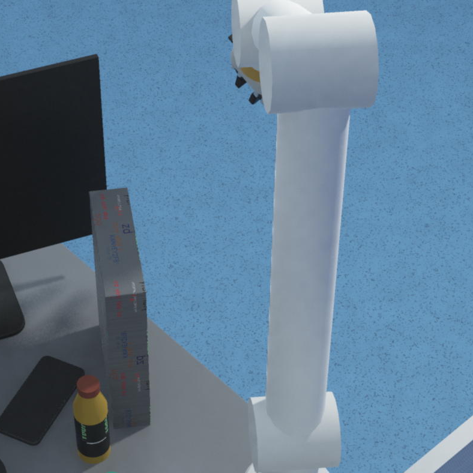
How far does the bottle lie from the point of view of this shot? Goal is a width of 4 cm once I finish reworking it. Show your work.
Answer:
Real size ≈ 4.4 cm
Edge pixels: (74, 420), (107, 418)
Size in pixels = √((107 − 74)² + (420 − 418)²) = 33 px
Focal length ≈ 1330 px
Distance = focal length × real size ÷ size in pixels = 1330 × 4.4 ÷ 33 = 177.3 cm
